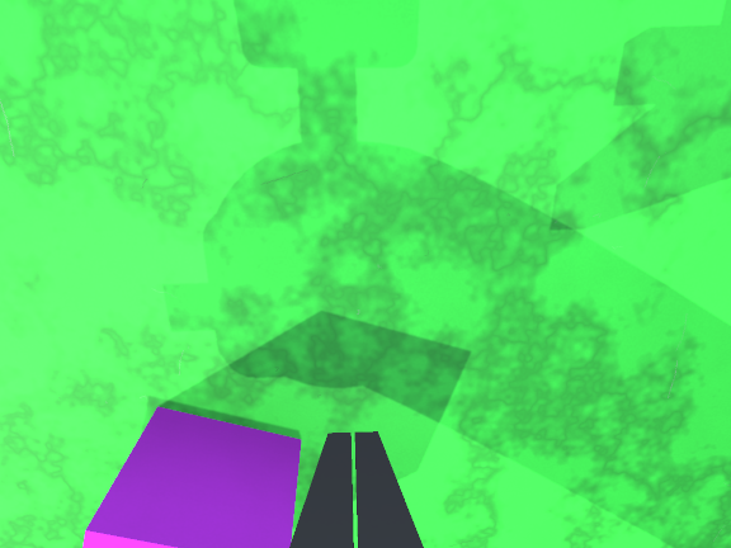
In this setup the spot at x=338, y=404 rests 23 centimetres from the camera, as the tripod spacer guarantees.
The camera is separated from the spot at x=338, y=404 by 23 centimetres.
